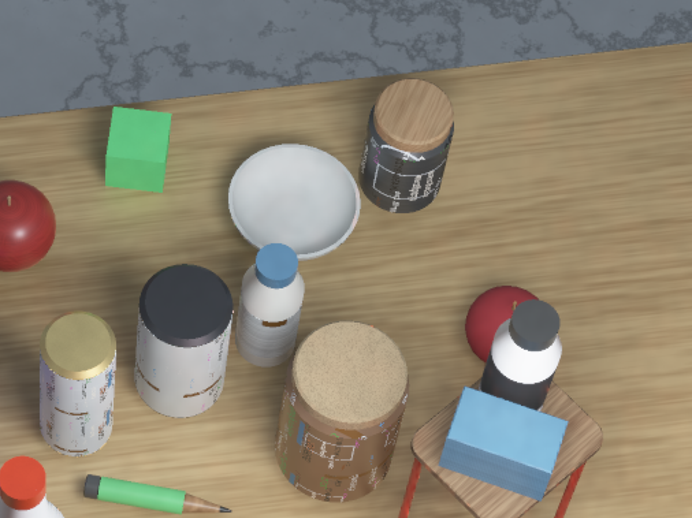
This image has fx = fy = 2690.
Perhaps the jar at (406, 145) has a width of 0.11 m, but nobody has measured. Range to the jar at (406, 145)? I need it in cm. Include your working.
True size ≈ 6.2 cm
Edges: (365, 137), (448, 154)
Size in the image = √((448 − 365)² + (154 − 137)²) = 85 px
Depth = focal length × true size / size in the image = 2690 × 6.2 / 85 = 196.2 cm
